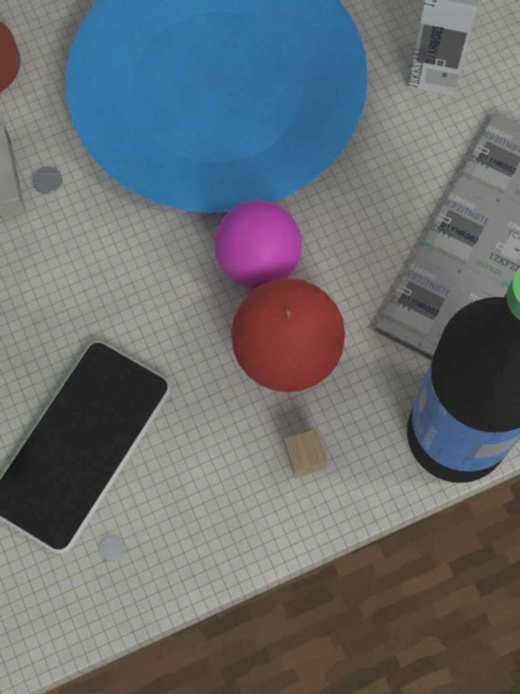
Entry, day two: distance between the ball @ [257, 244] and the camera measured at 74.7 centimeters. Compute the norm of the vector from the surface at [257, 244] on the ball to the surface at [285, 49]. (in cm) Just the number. 18.3
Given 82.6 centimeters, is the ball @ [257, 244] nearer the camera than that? yes
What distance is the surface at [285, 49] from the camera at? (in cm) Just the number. 85.1
